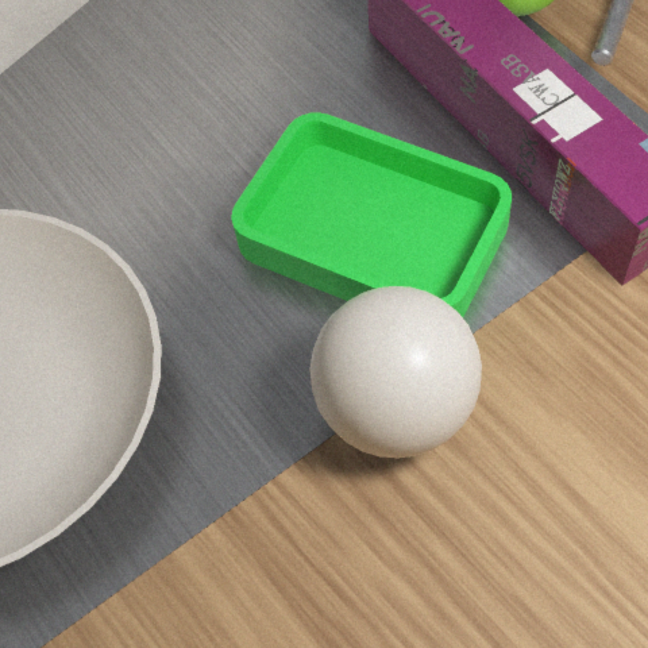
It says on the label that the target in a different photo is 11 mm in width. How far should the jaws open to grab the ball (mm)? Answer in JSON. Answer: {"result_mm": 63}
